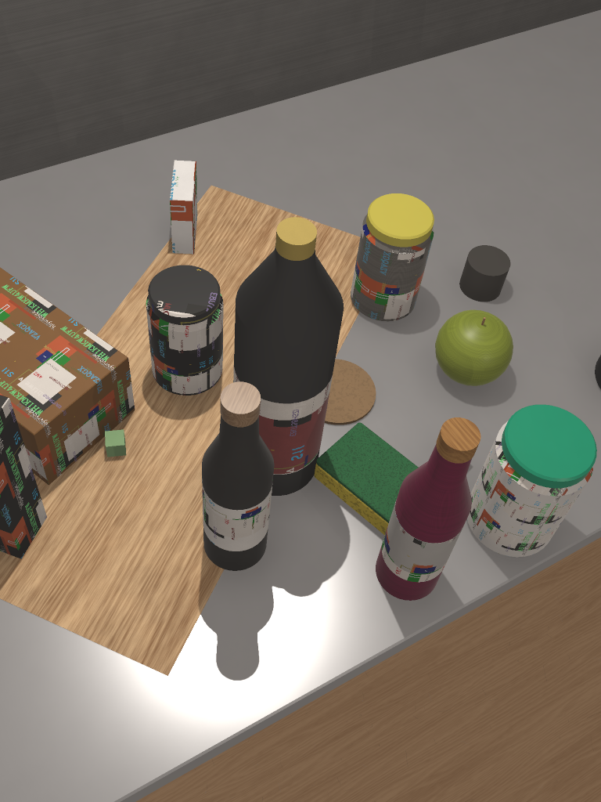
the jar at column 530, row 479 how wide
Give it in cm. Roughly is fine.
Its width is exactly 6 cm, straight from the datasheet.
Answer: 6 cm
